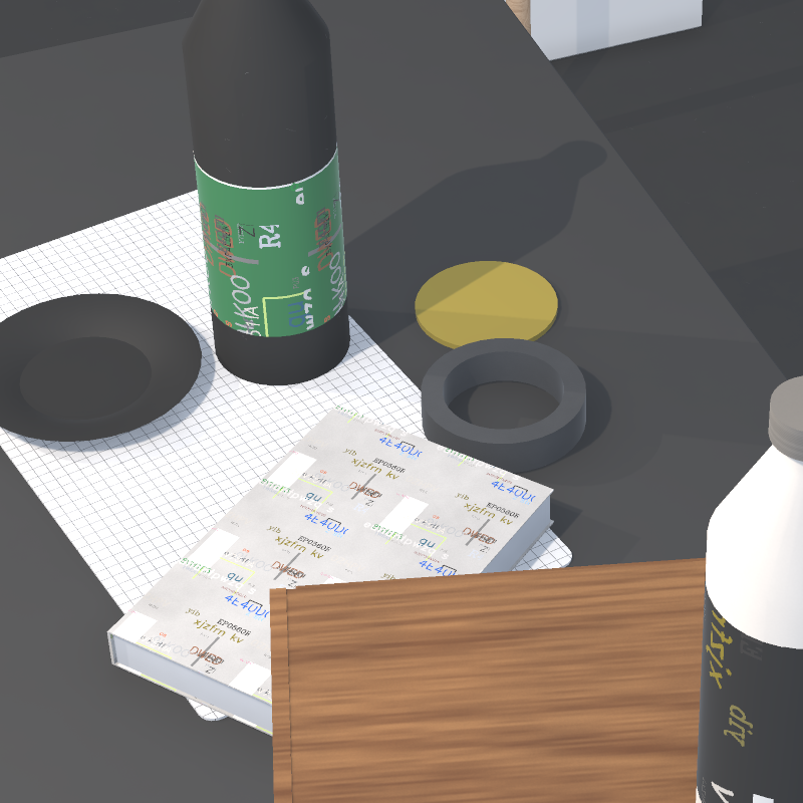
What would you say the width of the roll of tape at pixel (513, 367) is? 0.1 meters
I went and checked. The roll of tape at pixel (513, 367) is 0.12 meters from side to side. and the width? 0.12 meters
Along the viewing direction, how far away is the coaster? 2.13 meters
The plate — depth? 2.07 meters
